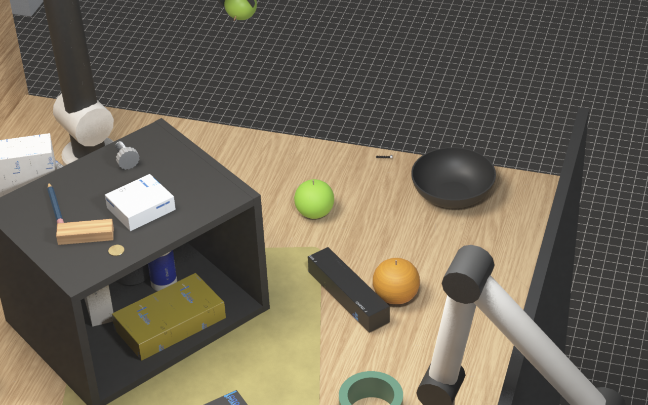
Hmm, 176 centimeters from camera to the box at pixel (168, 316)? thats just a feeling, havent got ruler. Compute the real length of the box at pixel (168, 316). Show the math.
Depth: about 254.3 cm
Endpoints: (123, 338), (214, 292)
Size in pixels = sqrt((214 - 123)^2 + (338 - 292)^2) = 102 px
Focal length: about 1470 px
True size = depth * size in pixels / focal length = 254.3 * 102 / 1470 = 17.6 cm
